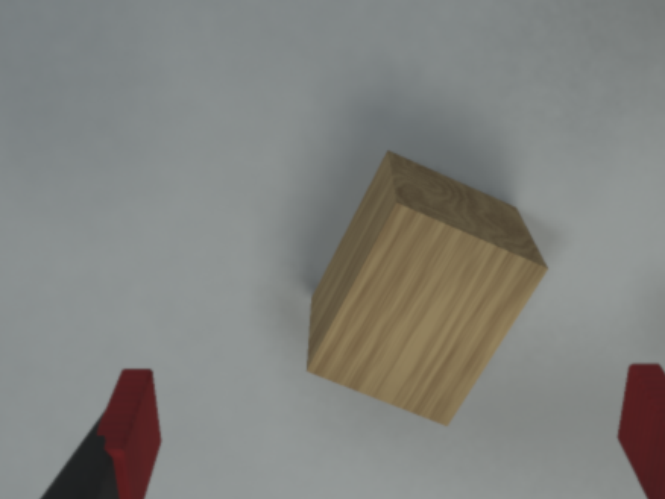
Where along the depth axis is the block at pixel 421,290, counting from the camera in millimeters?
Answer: About 196 millimetres.
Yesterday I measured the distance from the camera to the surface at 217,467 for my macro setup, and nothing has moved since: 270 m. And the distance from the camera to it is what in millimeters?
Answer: Roughly 270 millimetres. The 270 m figure must have the wrong number or unit.
